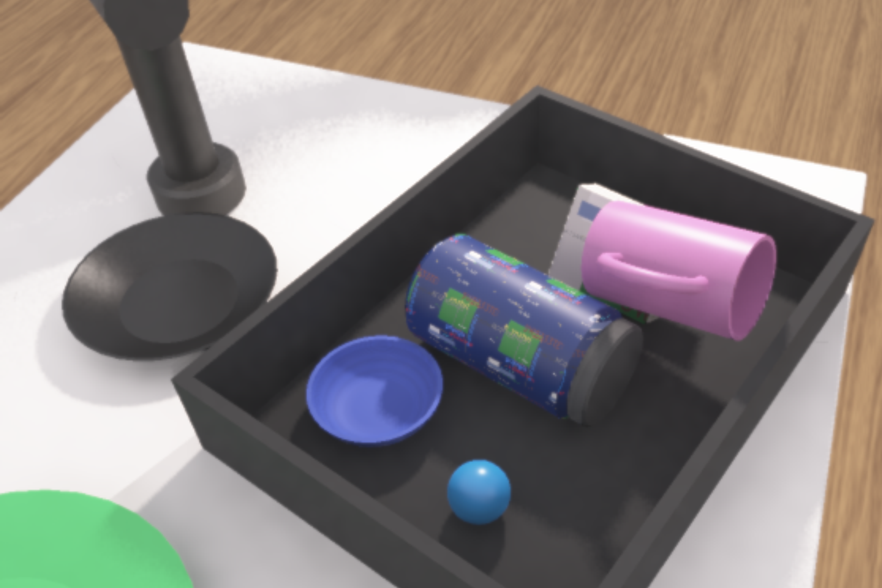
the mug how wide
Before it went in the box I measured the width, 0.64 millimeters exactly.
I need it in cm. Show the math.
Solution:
0.64 millimeters can't be right, so I'll go by the picture.
Distance ≈ 57.9 cm
Opposite edges: (665, 317), (690, 217)
Apparent size = sqrt((690 - 665)^2 + (317 - 217)^2) = 103 px
Focal length ≈ 890 px
Physical size = distance * apparent size / focal length = 57.9 * 103 / 890 = 6.7 cm
